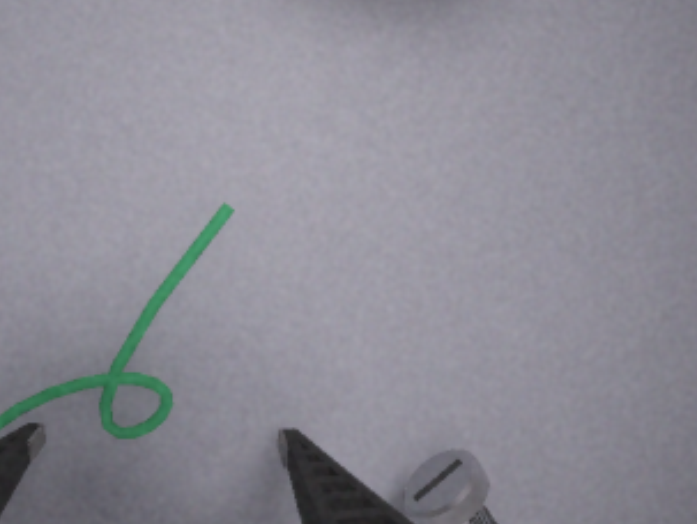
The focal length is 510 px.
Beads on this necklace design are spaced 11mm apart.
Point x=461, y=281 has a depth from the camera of 180mm.
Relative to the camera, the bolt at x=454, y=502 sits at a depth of 155mm.
